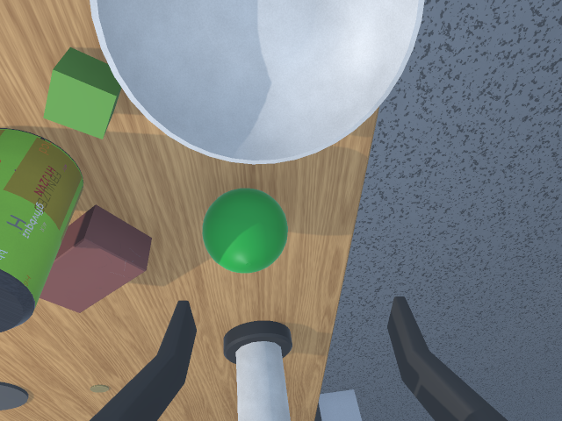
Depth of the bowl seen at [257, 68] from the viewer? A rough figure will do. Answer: Looks like 9 in.
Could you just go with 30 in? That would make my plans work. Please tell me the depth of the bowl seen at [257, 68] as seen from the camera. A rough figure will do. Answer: 9 in, roughly.
